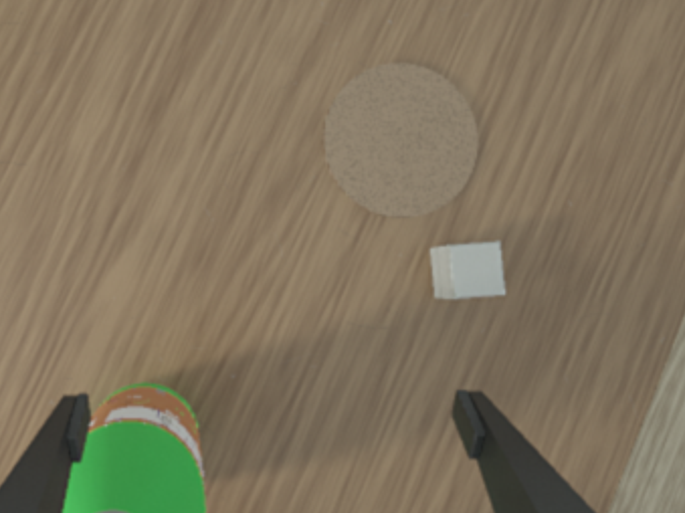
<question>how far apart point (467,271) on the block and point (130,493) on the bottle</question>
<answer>The vector from point (467,271) on the block to point (130,493) on the bottle has a length of 9 inches.</answer>
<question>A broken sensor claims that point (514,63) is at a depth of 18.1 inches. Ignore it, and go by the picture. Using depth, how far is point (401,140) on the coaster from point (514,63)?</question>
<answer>Measured in 3D, the distance from point (401,140) on the coaster to point (514,63) is 3.4 inches.</answer>
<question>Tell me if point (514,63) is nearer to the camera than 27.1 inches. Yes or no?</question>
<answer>Yes.</answer>
